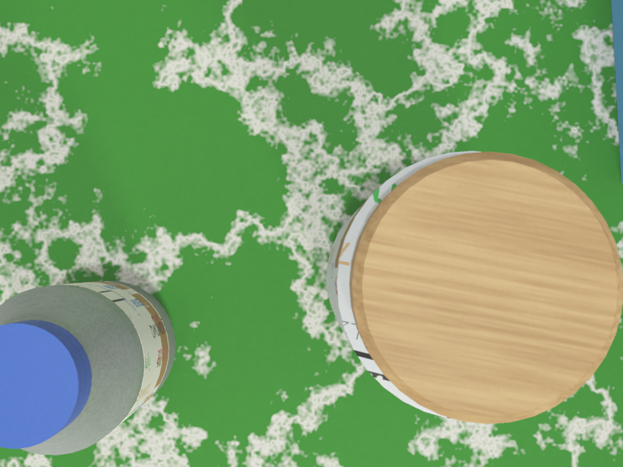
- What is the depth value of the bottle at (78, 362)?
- Relative to the camera, the bottle at (78, 362) sits at a depth of 21.1 cm.
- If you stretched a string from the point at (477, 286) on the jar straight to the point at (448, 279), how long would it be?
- The point at (477, 286) on the jar and the point at (448, 279) are 0.6 cm apart.
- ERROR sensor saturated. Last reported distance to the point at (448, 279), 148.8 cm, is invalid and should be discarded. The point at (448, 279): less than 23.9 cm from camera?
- Yes
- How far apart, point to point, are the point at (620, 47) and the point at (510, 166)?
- A straight line from the point at (620, 47) to the point at (510, 166) would be 15 cm long.
